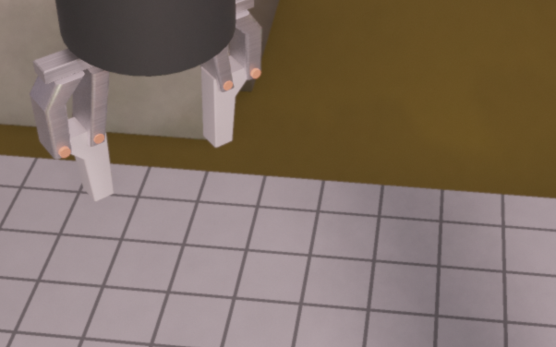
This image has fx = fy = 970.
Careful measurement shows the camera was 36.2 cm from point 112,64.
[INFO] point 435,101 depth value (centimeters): 182.4
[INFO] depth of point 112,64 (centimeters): 36.2
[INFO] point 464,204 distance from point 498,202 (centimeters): 2.4
